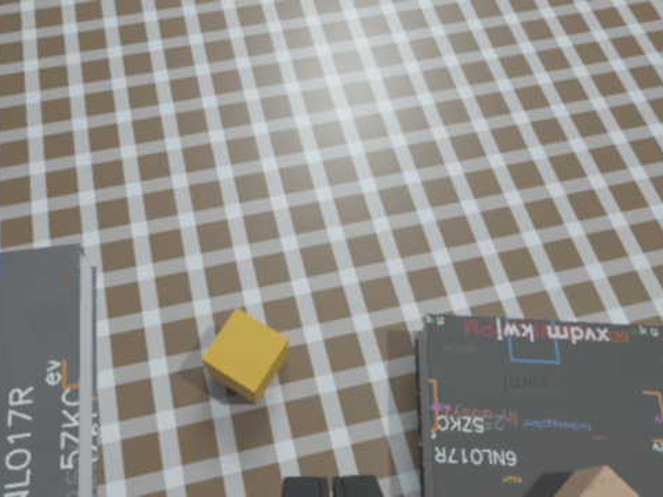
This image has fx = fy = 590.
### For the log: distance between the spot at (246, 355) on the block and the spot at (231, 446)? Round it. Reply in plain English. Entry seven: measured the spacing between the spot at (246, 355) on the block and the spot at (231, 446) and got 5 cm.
I get 5 cm.

